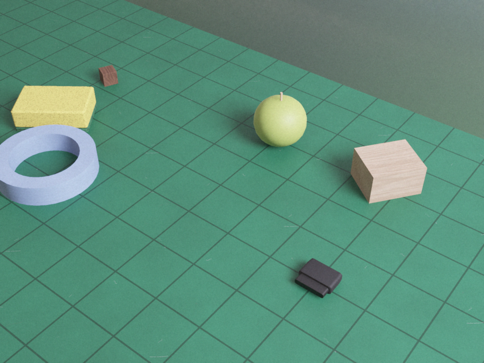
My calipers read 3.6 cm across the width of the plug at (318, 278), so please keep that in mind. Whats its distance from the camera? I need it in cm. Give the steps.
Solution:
True span = 3.6 cm (as stated)
Endpoints: (301, 268), (335, 288)
Span in the image = √((335 − 301)² + (288 − 268)²) = 39 px
Focal length ≈ 650 px
Distance from the camera = focal length × true span ÷ span in the image = 650 × 3.6 ÷ 39 = 60.0 cm
